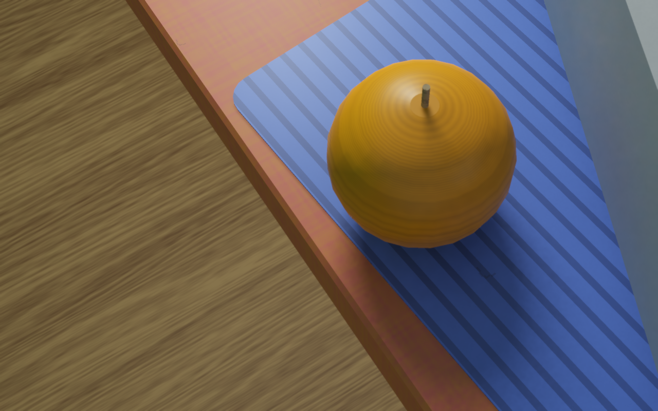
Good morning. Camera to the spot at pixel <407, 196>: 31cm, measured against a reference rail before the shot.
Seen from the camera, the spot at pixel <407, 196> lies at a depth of 31cm.
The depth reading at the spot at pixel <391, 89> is 32cm.
